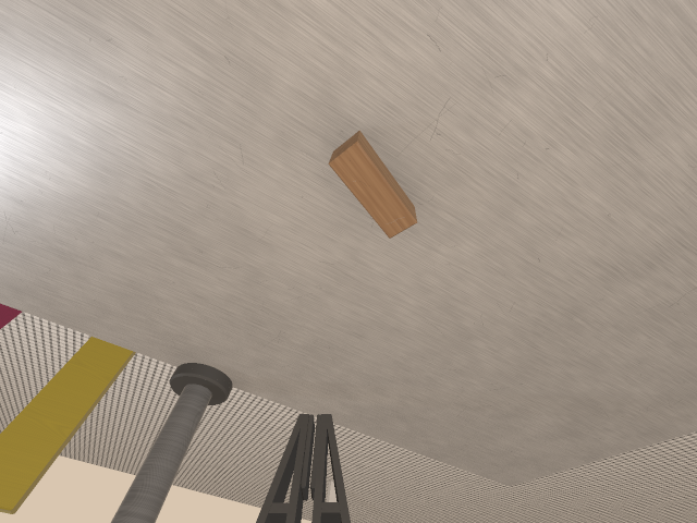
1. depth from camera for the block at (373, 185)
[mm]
225 mm
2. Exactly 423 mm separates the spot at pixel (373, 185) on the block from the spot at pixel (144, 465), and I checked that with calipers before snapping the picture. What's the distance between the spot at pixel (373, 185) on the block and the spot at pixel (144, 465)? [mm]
423 mm
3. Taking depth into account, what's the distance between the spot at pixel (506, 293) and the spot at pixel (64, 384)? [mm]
1563 mm
